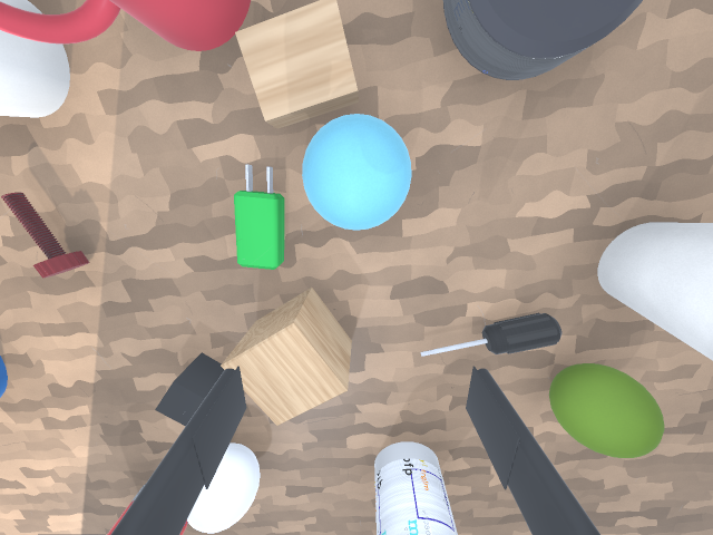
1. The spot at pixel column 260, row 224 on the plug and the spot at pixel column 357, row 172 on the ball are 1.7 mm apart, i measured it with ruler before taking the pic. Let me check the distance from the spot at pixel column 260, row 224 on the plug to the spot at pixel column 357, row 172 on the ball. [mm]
Roughly 76 mm. The 1.7 mm figure must have the wrong number or unit.
